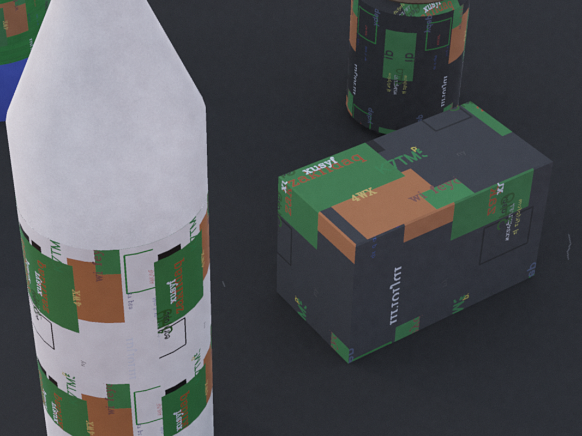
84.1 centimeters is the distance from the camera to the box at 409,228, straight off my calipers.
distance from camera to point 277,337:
89.9 centimeters
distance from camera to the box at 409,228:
84.1 centimeters
